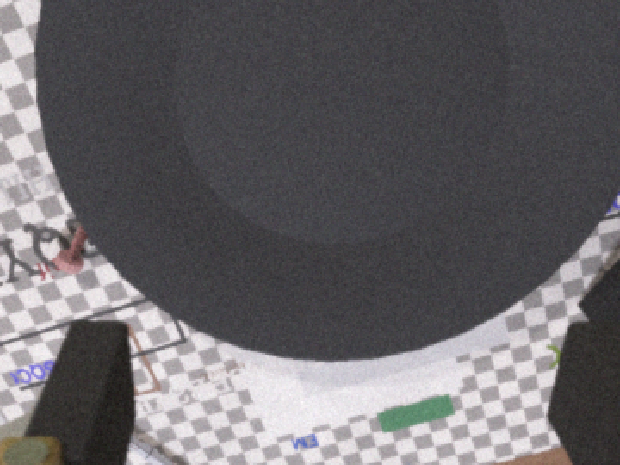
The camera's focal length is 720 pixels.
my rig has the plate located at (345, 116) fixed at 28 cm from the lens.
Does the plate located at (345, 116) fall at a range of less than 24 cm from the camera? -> Nope.
